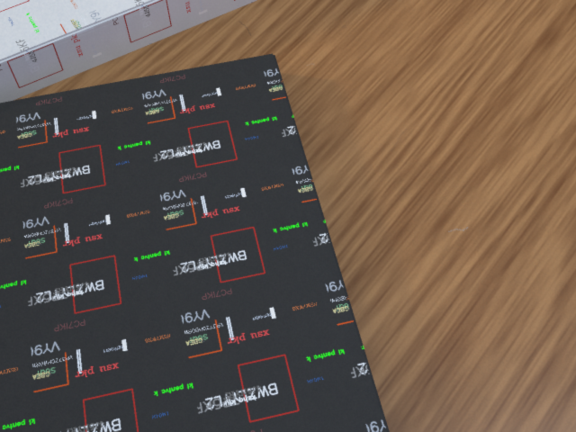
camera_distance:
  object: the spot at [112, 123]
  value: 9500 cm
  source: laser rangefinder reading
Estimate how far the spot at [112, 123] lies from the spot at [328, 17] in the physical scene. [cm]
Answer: 12.2 cm.
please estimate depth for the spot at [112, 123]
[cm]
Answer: Roughly 33.5 cm. The 9500 cm figure must have the wrong number or unit.
